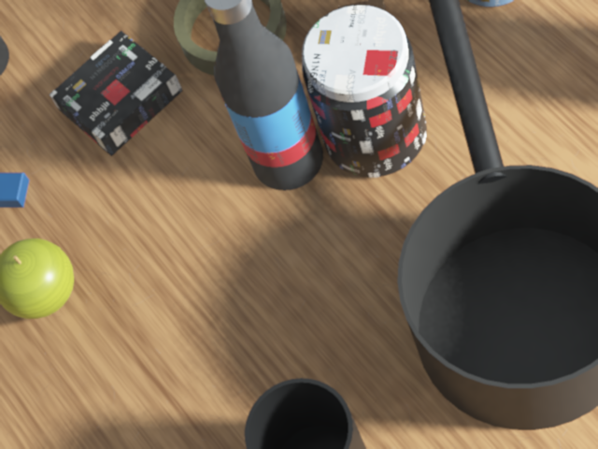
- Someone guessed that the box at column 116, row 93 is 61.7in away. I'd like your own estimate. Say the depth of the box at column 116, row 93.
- 46in
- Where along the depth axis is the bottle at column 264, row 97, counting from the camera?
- 39.6in
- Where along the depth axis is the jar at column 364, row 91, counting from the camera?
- 39.6in
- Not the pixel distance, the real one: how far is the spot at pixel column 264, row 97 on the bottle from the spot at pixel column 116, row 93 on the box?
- 8.2in
